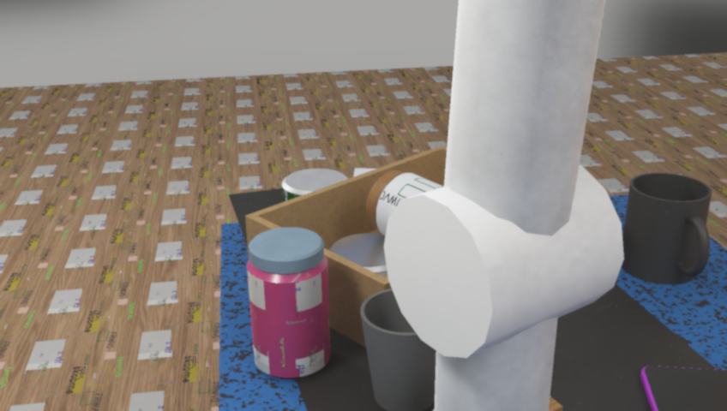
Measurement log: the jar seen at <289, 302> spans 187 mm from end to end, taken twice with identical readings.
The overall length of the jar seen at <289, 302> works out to 187 mm.
